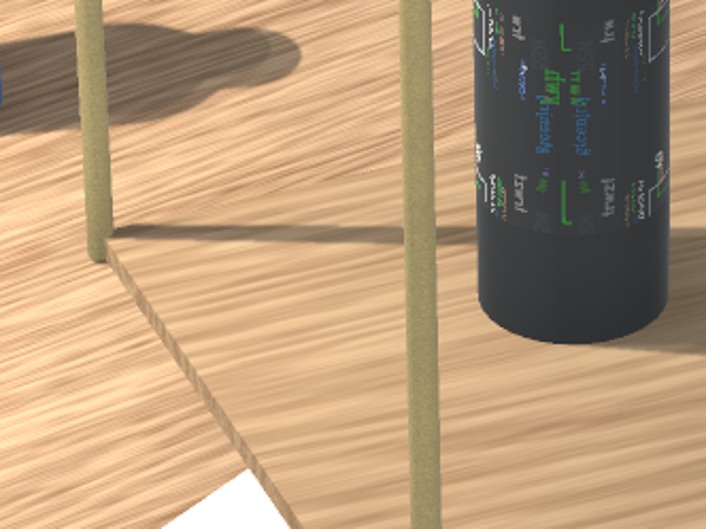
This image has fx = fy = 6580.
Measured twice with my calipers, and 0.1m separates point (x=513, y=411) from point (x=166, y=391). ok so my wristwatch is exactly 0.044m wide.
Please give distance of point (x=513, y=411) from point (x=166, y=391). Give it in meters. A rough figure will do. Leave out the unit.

0.1

